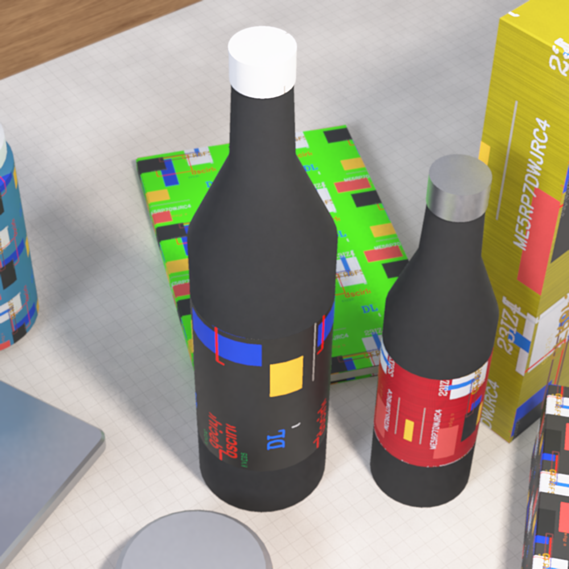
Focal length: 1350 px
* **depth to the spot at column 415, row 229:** 95.3 centimetres
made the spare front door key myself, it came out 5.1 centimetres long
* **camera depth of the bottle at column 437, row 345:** 68.8 centimetres
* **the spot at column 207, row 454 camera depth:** 77.1 centimetres
